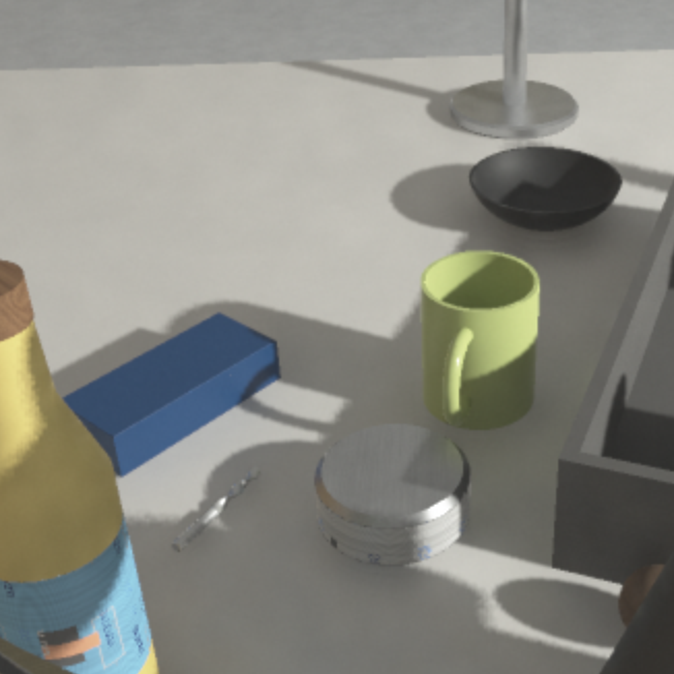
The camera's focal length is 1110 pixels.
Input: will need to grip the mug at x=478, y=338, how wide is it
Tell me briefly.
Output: Something like 0.068 meters.
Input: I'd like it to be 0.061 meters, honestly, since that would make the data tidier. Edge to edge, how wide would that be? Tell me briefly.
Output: Probably around 0.068 meters.
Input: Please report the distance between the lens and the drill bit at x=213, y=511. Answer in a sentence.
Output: It's about 0.615 meters away.
